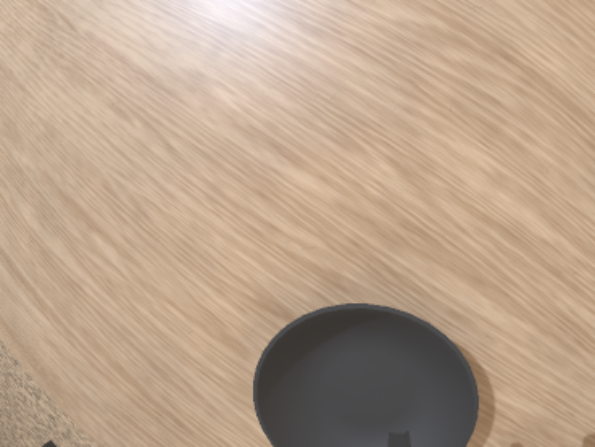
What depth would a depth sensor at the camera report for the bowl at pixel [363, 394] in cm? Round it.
25
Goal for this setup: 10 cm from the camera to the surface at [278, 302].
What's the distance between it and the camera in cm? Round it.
26
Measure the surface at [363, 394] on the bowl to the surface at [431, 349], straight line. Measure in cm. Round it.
6
